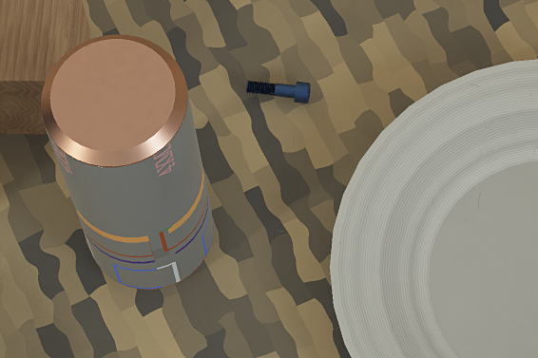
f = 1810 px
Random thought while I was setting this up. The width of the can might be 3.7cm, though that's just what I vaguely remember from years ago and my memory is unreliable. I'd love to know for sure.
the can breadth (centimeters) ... 5.2
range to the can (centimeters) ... 63.9
